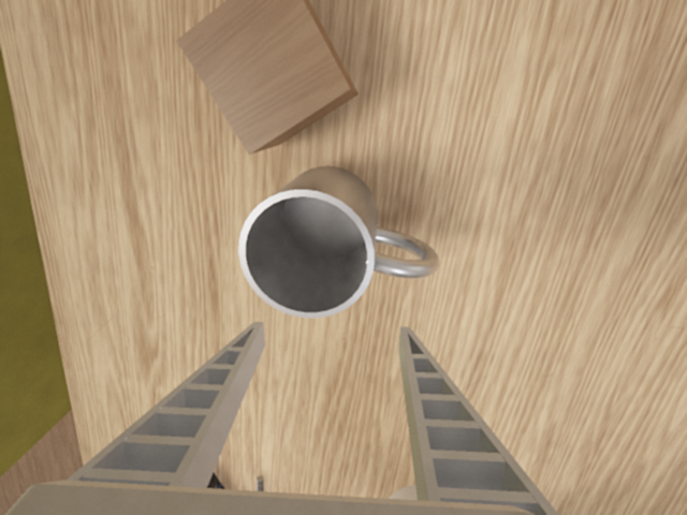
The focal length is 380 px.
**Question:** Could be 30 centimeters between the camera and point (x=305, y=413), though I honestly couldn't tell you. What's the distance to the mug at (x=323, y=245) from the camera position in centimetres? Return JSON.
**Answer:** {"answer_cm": 25.9}

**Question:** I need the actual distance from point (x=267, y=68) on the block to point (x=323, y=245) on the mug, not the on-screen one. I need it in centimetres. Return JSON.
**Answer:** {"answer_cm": 11.8}

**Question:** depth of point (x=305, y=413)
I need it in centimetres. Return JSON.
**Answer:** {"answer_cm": 31.8}

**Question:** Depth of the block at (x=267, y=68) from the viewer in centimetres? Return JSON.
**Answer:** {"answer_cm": 17.3}

